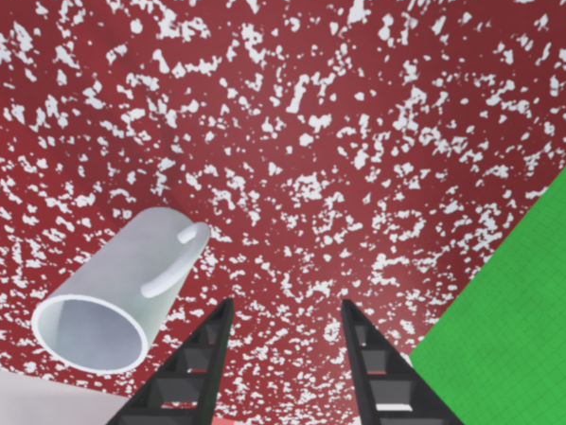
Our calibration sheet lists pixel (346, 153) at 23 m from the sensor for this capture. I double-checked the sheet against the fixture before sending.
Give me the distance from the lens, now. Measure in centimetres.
Roughly 23.4cm. The 23 m figure must have the wrong number or unit.
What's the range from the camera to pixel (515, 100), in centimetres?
Approx. 21.2cm
